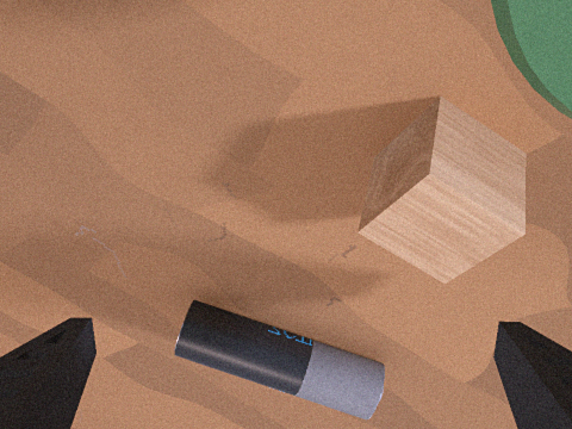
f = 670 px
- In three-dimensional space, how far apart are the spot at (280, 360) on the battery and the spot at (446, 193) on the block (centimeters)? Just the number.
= 7.6
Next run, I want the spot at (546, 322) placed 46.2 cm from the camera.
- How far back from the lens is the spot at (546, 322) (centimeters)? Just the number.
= 14.2
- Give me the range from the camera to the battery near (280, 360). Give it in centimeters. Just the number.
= 15.9
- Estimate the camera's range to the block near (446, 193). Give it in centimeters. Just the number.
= 9.7
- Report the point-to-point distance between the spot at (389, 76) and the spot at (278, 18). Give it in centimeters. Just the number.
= 1.9
